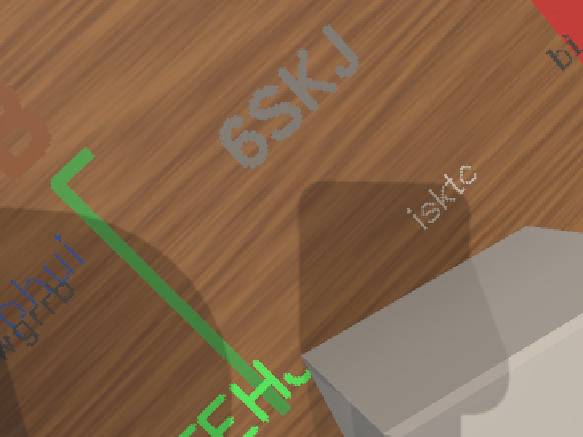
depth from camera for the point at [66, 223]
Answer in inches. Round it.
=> 6
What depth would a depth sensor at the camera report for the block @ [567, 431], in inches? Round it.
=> 5
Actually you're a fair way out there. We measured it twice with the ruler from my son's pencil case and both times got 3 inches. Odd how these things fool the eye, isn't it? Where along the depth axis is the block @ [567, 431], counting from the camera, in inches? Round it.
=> 3
